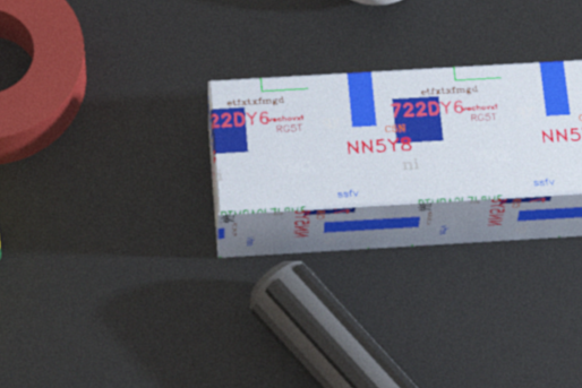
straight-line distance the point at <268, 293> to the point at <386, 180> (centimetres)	5.2
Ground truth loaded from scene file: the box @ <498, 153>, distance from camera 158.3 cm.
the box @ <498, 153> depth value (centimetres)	158.3
